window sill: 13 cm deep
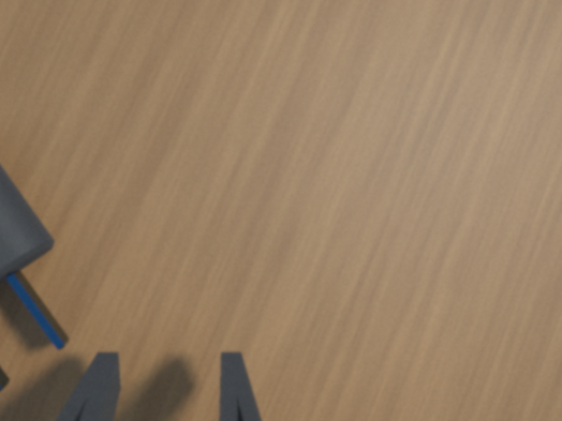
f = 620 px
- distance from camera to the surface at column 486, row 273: 14 cm
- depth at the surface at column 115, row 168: 12 cm
